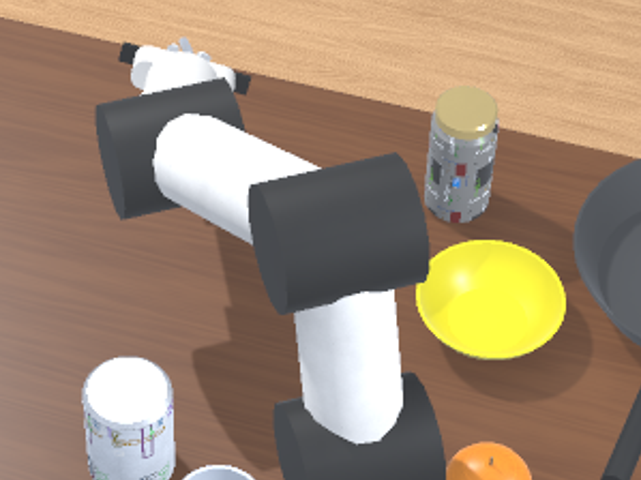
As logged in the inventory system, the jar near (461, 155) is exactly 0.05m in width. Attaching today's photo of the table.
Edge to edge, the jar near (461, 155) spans 0.05m.
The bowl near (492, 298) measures 0.11m across.
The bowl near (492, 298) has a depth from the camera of 1.78m.
